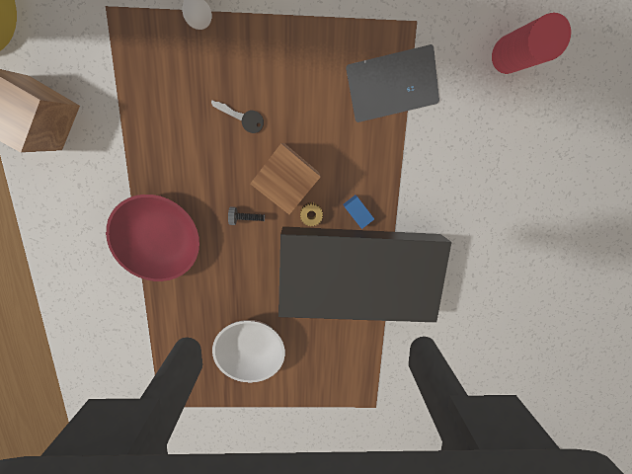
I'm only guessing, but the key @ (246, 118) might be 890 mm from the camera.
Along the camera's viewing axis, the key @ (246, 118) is 321 mm out.
